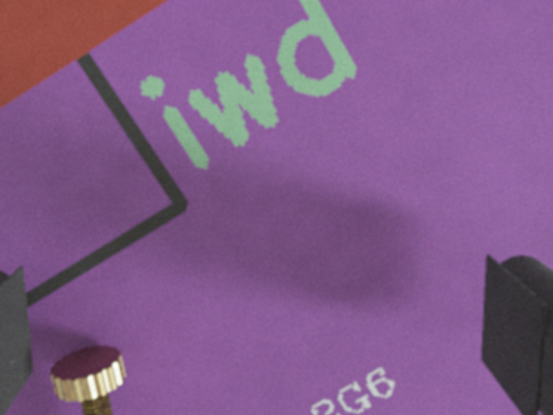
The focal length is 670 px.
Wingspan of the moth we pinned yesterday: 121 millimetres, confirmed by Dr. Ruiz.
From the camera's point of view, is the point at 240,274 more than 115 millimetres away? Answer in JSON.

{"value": true}

